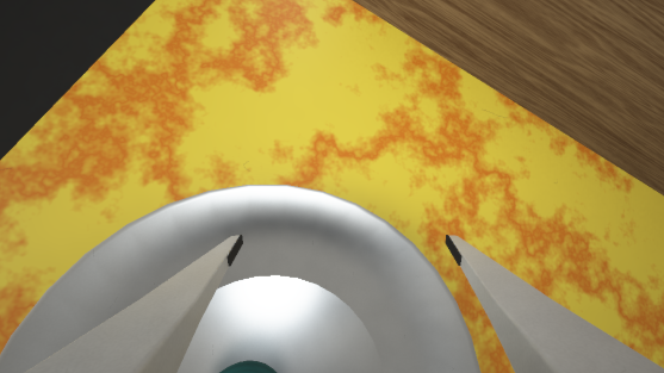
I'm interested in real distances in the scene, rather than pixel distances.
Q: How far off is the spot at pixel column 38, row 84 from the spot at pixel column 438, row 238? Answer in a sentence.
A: Measured in 3D, the distance from the spot at pixel column 438, row 238 to the spot at pixel column 38, row 84 is 1259 millimetres.
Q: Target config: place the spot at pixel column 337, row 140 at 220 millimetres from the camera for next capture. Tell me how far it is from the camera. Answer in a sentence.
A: The distance between the lens and the spot at pixel column 337, row 140 is 216 millimetres.
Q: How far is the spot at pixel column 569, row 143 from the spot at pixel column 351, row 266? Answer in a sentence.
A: The straight-line distance between the spot at pixel column 569, row 143 and the spot at pixel column 351, row 266 is 211 millimetres.
